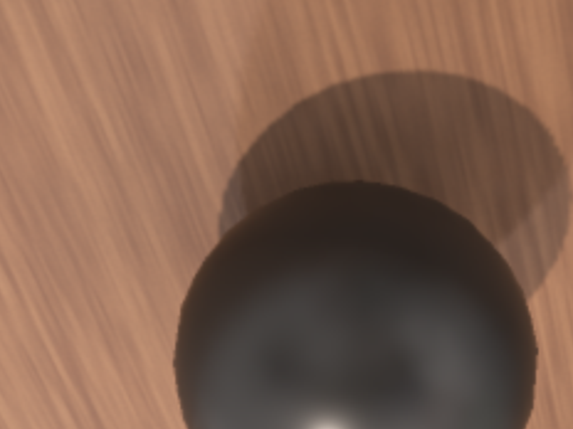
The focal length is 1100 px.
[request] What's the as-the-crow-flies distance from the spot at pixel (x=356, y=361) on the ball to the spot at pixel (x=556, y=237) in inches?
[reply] 2.6
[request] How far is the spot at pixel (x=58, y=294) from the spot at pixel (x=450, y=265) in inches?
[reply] 3.3
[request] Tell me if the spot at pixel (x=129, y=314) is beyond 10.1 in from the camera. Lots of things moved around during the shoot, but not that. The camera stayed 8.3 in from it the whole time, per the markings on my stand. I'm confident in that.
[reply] No
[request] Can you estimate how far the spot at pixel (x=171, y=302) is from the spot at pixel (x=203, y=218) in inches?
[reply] 0.8
